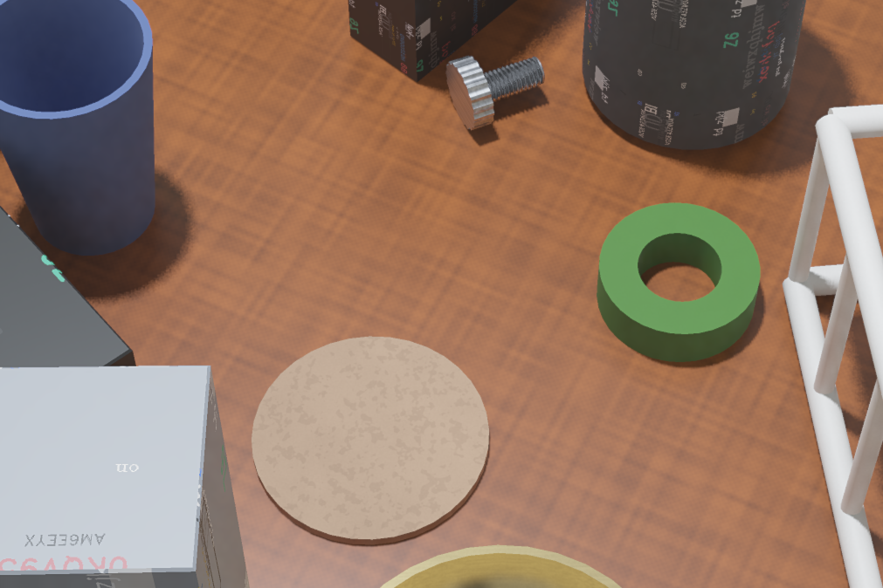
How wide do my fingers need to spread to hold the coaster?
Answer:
8.5 centimetres
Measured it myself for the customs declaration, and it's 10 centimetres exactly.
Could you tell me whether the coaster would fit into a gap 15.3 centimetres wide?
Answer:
yep
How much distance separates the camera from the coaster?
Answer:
90.7 centimetres
